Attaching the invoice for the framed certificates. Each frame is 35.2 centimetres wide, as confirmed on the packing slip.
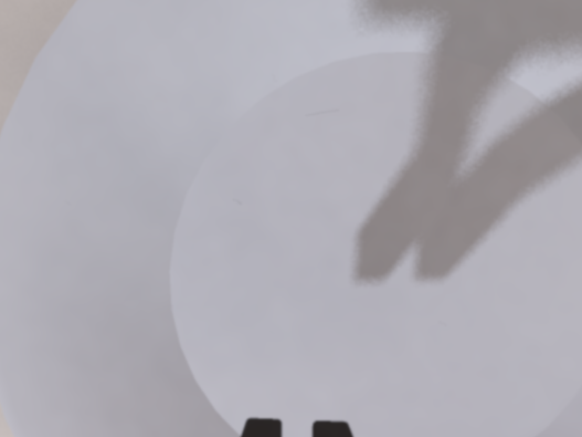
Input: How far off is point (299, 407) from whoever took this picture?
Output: 19.1 centimetres
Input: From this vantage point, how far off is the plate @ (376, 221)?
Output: 18.3 centimetres
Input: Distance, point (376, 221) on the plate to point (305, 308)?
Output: 2.8 centimetres
